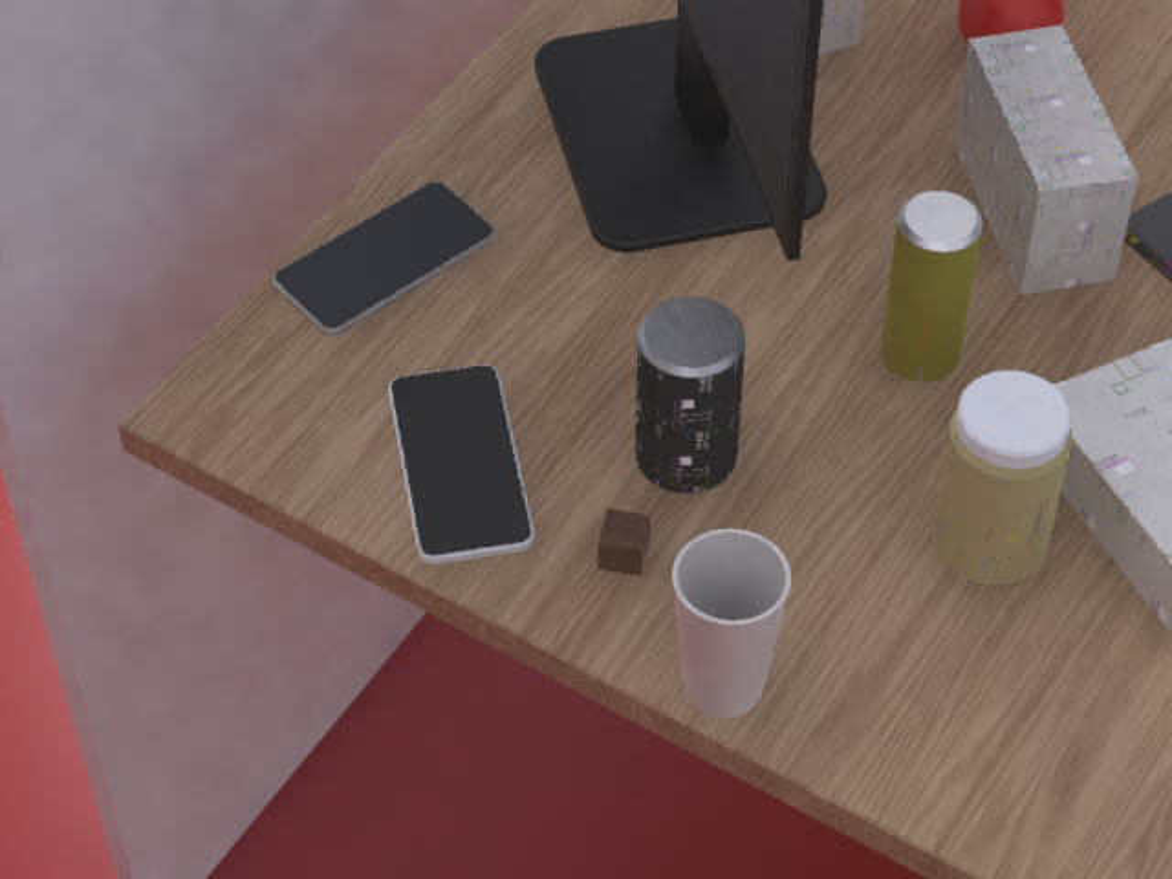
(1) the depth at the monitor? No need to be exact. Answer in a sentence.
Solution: The distance from the camera to the monitor is 1.8 m.
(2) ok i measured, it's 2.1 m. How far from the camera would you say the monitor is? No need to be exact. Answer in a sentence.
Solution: Seen from the camera, the monitor lies at a depth of 2.1 m.
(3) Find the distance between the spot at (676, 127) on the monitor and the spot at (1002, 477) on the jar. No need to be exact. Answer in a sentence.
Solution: The 3D distance between the spot at (676, 127) on the monitor and the spot at (1002, 477) on the jar comes to 0.5 m.
